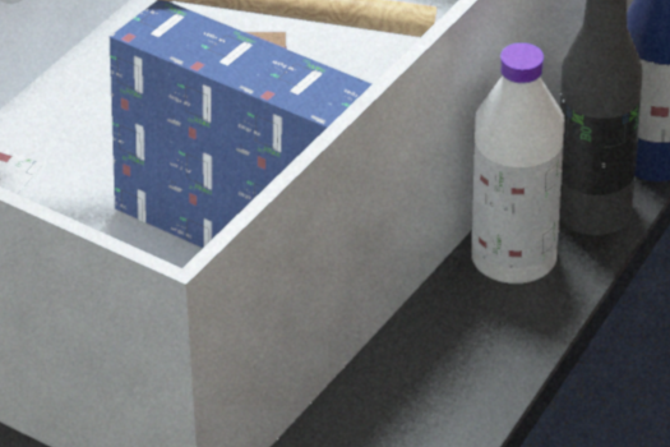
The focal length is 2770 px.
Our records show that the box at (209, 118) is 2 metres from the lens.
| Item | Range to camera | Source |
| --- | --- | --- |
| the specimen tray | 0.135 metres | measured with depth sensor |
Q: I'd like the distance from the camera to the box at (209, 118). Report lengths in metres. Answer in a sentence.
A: The box at (209, 118) has a depth from the camera of 2 metres.
